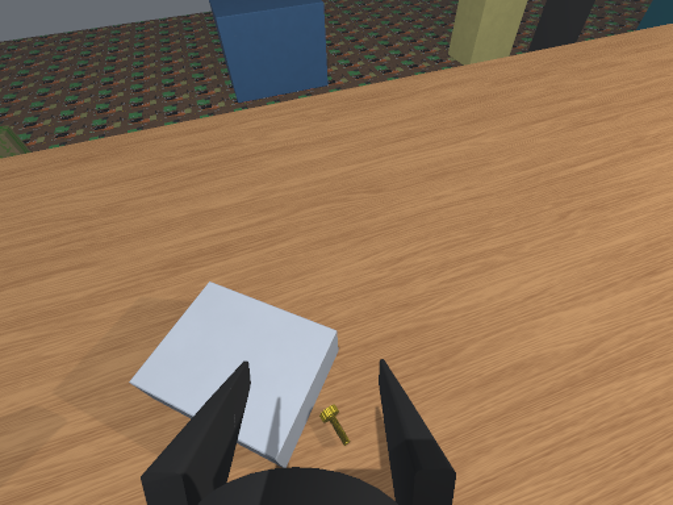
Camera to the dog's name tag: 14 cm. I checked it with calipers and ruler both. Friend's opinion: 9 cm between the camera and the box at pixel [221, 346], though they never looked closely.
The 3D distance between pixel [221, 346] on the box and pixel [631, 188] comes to 50 cm.
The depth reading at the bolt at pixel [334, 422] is 25 cm.
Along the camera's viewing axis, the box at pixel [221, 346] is 26 cm out.
